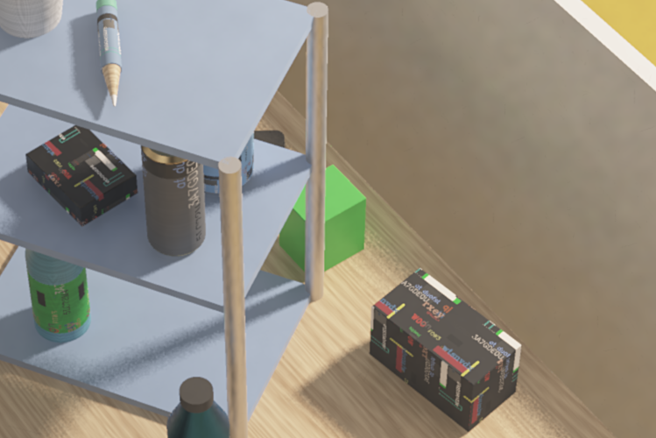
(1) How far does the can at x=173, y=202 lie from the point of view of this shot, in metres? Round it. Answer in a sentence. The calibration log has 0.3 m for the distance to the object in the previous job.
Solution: I'd estimate 2.1 m.
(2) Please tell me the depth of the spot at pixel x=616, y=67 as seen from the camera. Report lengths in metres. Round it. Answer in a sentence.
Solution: I'd estimate 2.3 m.
